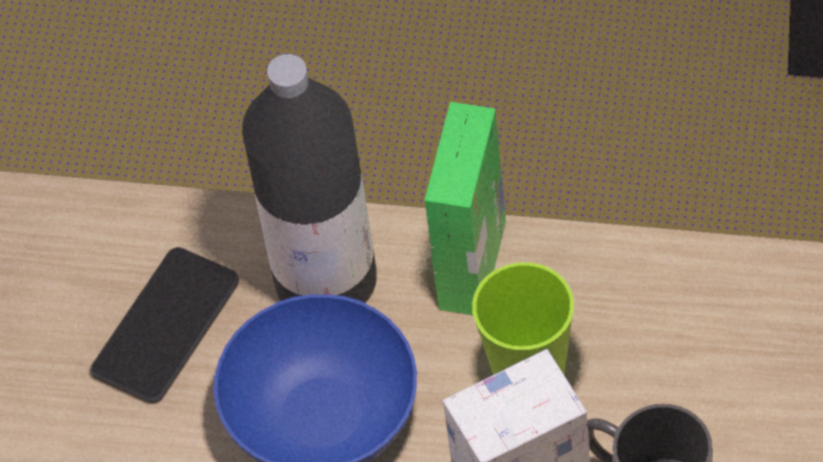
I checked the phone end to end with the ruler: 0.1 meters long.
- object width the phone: 0.05 meters
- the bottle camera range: 1.98 meters
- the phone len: 0.1 meters
